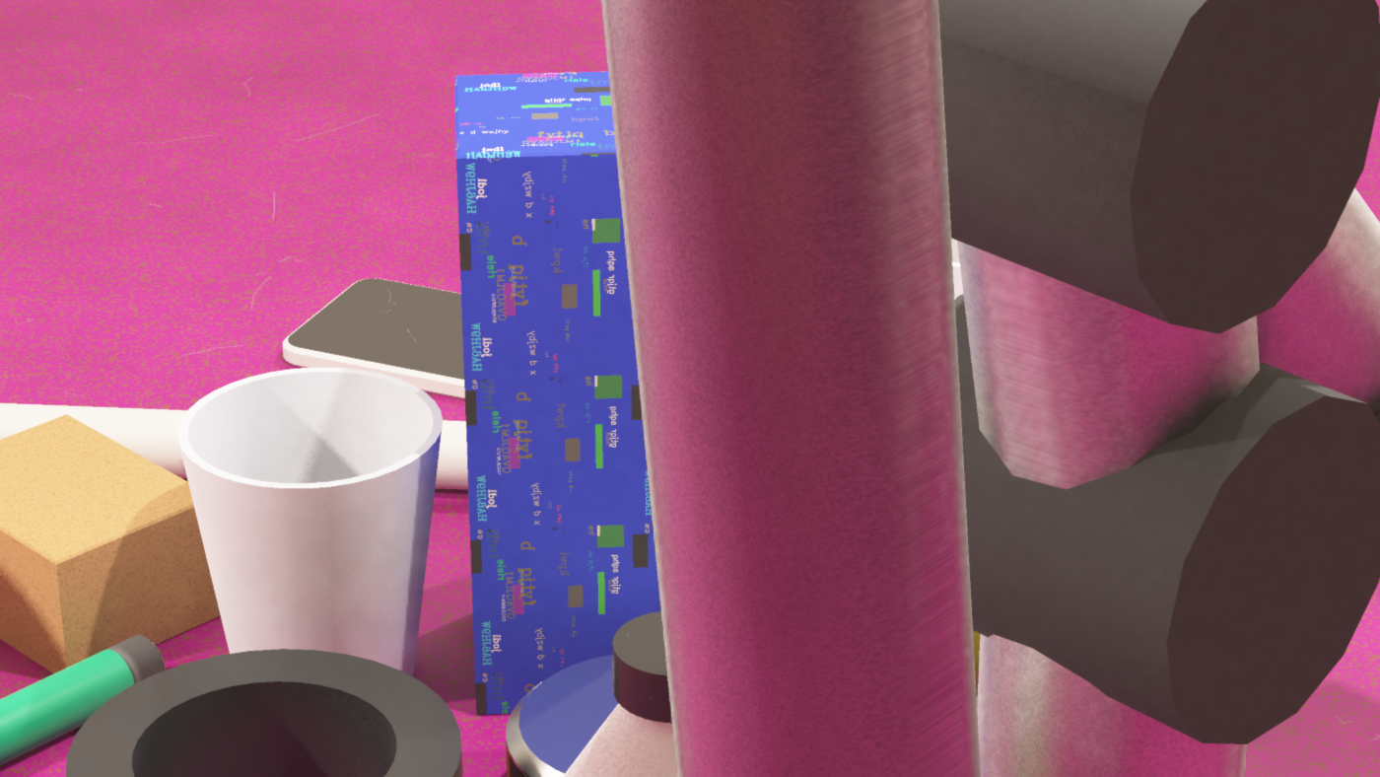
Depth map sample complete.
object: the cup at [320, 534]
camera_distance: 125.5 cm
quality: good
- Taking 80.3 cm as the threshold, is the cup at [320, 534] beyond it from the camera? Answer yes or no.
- yes
